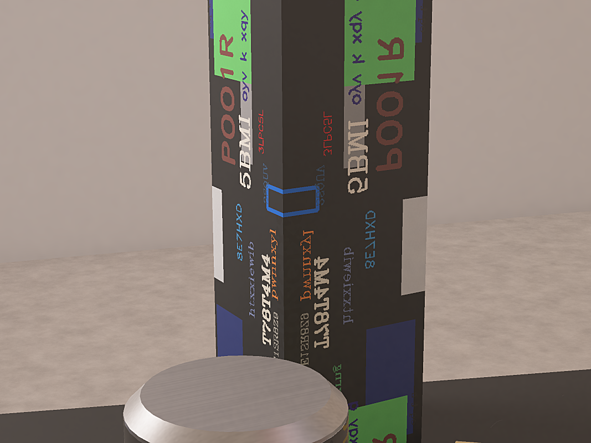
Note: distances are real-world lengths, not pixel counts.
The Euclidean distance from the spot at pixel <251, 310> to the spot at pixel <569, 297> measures 242 cm.
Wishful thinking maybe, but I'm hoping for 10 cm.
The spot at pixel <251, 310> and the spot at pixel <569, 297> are 242 cm apart.
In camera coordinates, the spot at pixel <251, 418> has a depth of 26 cm.
